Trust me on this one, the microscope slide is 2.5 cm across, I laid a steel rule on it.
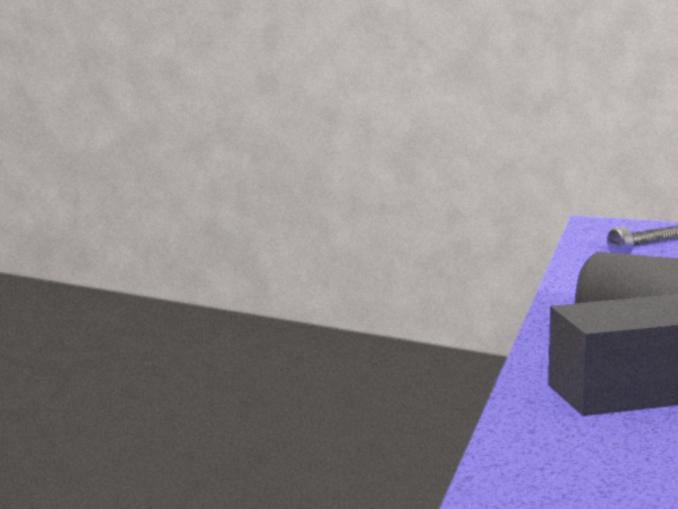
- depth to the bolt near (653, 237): 70 cm
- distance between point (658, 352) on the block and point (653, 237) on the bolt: 16.6 cm
